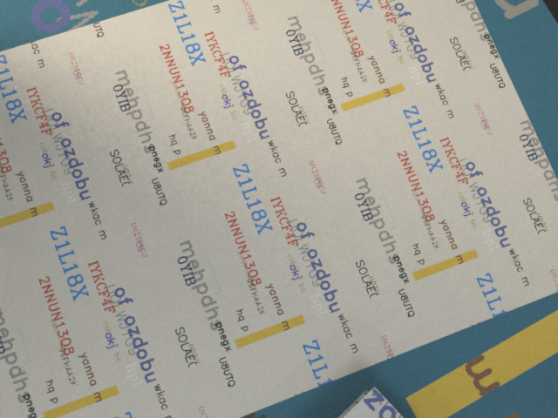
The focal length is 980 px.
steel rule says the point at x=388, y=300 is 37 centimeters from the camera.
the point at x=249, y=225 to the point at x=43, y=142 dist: 8 centimeters
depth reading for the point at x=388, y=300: 37 centimeters
